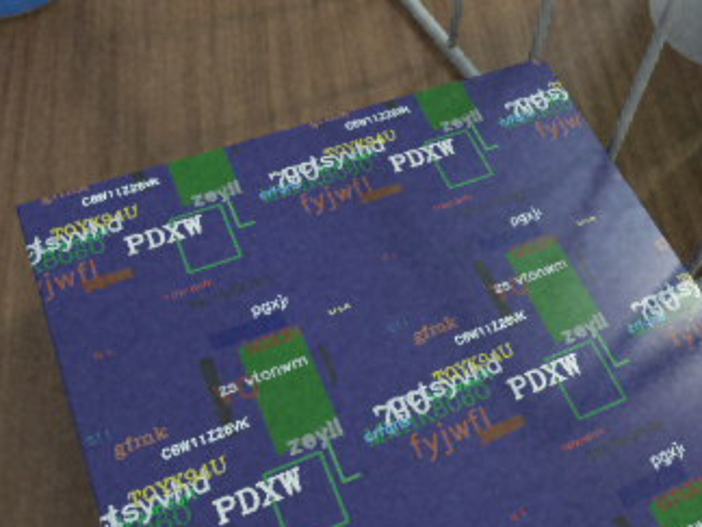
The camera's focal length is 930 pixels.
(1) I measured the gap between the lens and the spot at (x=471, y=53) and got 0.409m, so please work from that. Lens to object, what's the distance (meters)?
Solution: Depth: 0.409m.
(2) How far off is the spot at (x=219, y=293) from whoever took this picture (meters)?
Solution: That's 0.279m.
